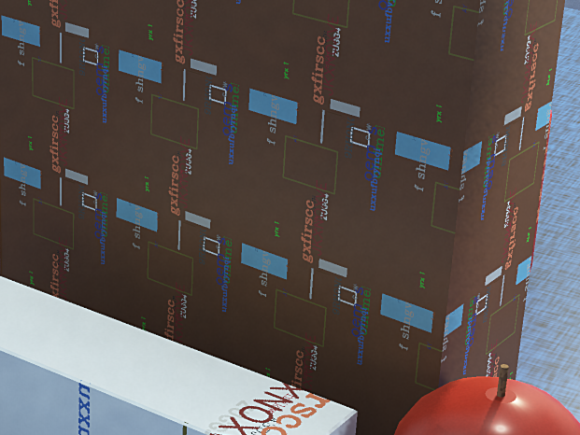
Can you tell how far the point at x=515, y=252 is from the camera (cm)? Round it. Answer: Its depth is about 57 cm.
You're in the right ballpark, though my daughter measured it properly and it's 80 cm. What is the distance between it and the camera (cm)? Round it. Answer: Based on your figure, 80 cm.
